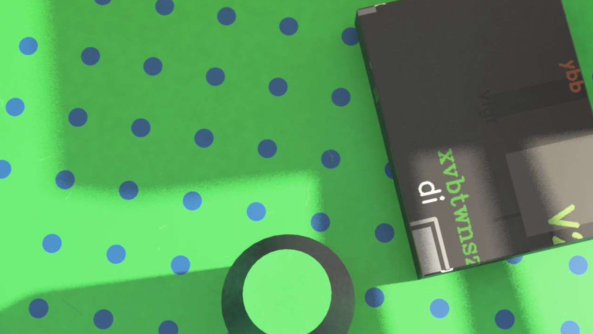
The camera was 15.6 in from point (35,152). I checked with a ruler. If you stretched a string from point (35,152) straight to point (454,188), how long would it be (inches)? I get 5.8 in.
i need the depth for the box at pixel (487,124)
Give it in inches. 15 in from the camera.
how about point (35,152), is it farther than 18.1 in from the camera Nope.
